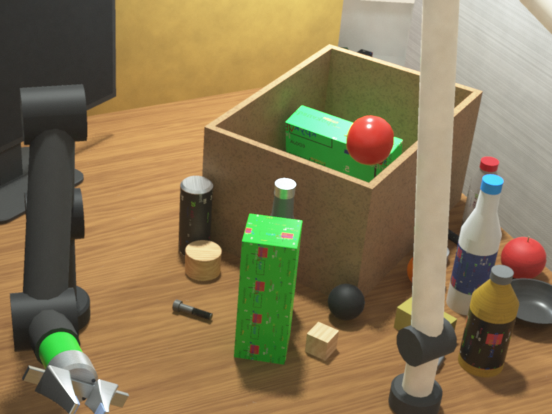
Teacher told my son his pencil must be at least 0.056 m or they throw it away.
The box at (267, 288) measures 0.08 m across.
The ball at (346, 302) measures 0.06 m across.
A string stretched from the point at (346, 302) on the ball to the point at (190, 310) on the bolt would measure 0.24 m.
